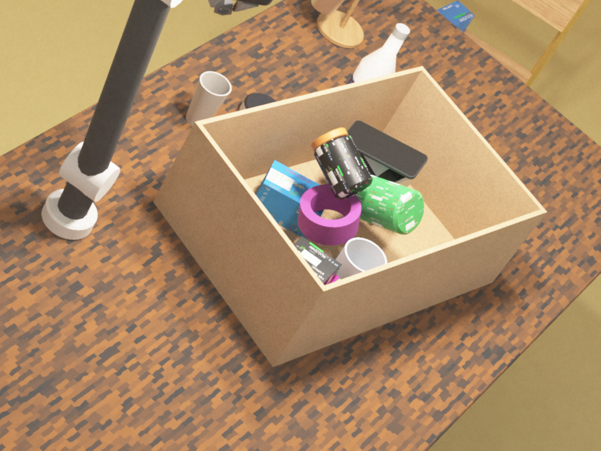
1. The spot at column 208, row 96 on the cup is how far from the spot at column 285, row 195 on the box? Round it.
~25 centimetres
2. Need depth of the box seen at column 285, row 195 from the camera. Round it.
Roughly 308 centimetres from the viewpoint.
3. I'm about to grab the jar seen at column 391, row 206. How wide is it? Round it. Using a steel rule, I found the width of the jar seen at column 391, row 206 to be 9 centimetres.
9 centimetres wide.
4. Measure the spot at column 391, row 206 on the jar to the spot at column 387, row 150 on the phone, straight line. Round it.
Straight line: 17 centimetres.
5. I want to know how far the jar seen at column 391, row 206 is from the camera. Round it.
315 centimetres from the camera.
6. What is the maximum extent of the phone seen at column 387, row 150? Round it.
It's 17 centimetres long.
